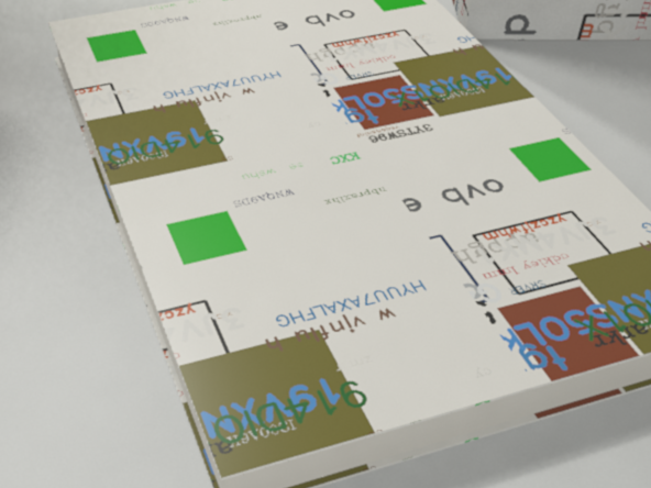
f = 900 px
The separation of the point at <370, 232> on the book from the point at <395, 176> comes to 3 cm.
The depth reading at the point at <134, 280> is 28.3 cm.
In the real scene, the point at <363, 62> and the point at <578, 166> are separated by 9.4 cm, point to point.
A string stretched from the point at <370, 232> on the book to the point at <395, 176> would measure 3 cm.
